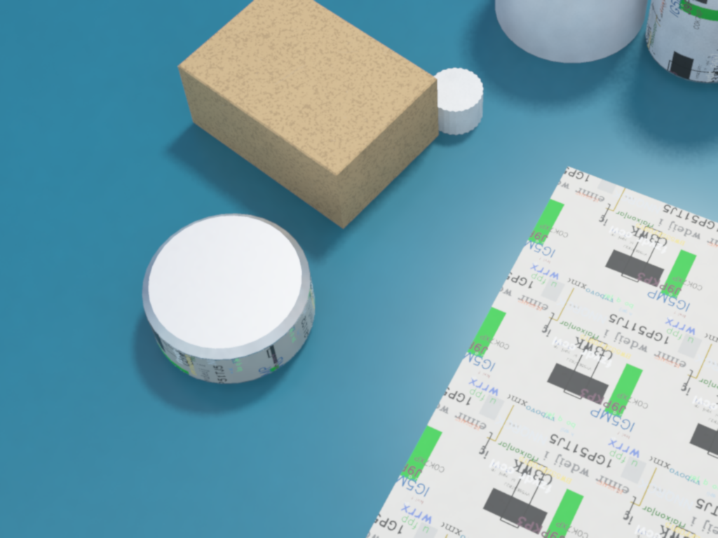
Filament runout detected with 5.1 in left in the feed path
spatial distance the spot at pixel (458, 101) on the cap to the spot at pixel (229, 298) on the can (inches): 7
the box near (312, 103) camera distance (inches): 28
